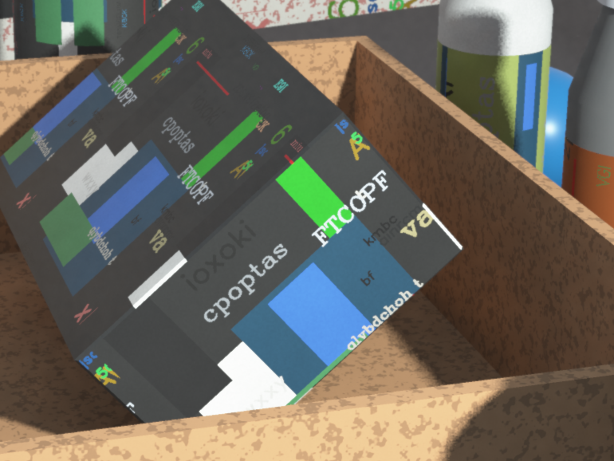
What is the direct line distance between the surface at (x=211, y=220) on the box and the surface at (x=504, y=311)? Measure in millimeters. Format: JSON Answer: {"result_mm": 126}
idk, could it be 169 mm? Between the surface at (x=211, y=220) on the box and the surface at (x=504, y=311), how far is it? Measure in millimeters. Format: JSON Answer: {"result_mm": 126}
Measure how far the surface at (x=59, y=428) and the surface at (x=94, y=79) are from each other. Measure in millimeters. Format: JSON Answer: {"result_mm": 135}
